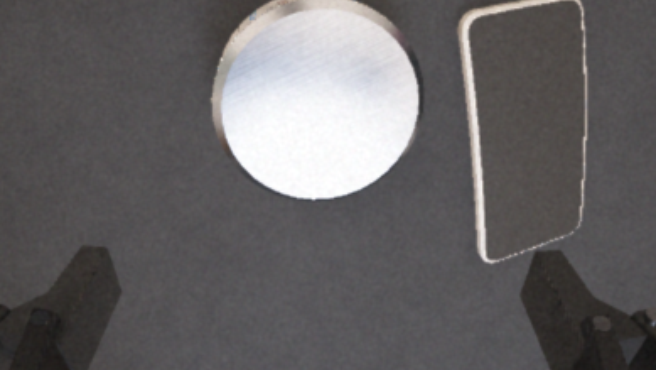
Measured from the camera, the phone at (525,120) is 9 in away.
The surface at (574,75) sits 9 in from the camera.
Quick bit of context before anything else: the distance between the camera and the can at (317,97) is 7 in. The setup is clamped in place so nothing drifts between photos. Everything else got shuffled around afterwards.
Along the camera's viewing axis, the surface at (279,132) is 7 in out.
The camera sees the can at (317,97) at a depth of 7 in.
